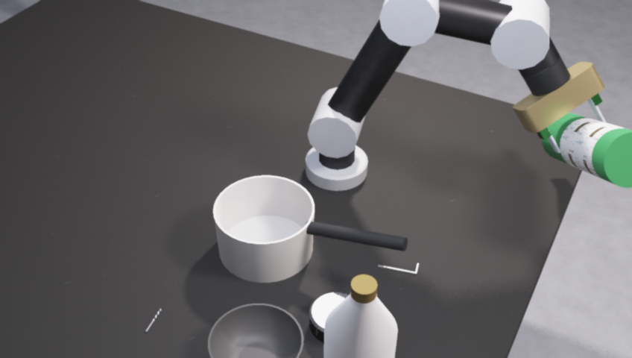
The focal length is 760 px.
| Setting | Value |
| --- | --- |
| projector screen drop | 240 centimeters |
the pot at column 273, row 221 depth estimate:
138.6 centimeters
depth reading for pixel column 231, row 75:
176.7 centimeters
